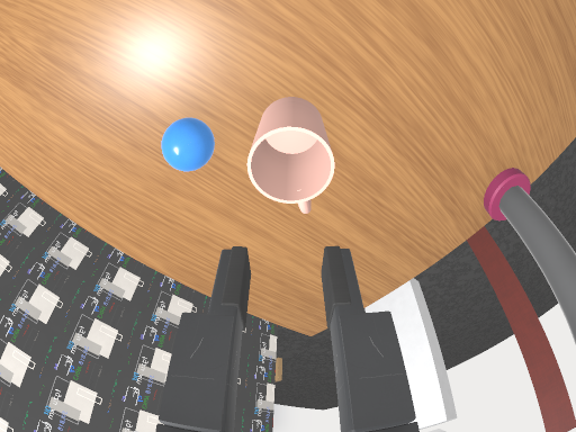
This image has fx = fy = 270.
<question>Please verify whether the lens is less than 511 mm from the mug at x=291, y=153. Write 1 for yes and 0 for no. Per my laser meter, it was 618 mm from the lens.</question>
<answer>0</answer>
